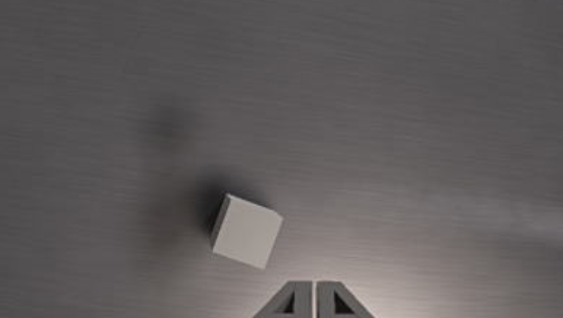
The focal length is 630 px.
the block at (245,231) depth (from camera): 0.261 metres
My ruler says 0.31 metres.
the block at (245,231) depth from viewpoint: 0.31 metres
